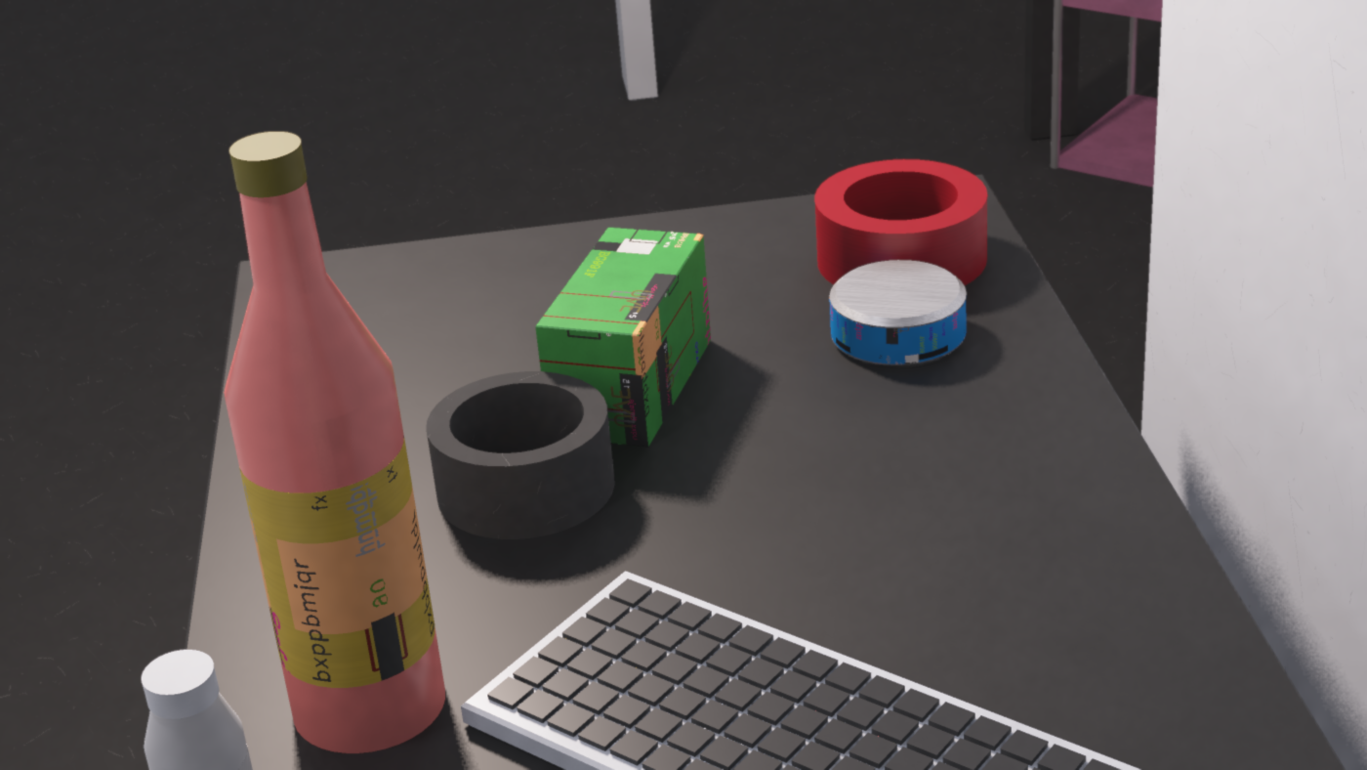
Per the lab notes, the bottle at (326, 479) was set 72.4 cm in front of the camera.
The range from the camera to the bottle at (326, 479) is 72.4 cm.
